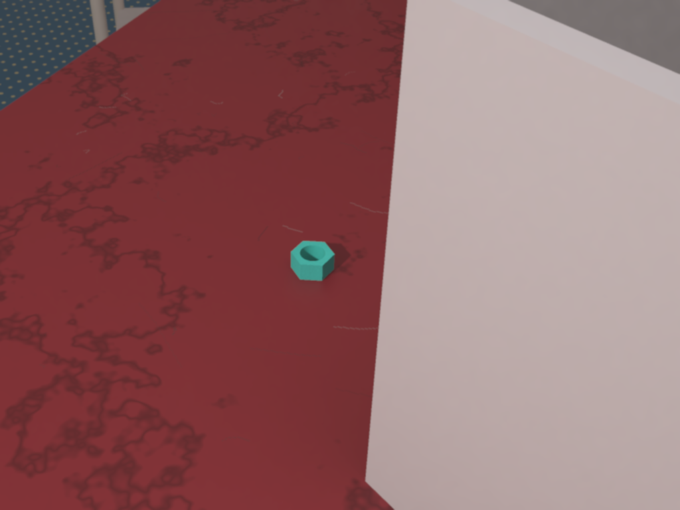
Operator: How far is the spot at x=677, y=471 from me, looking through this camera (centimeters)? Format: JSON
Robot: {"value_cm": 18.1}
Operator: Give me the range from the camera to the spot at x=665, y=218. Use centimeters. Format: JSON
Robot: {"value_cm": 15.9}
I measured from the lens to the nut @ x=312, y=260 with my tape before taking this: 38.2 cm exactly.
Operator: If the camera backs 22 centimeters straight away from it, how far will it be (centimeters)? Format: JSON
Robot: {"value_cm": 60.2}
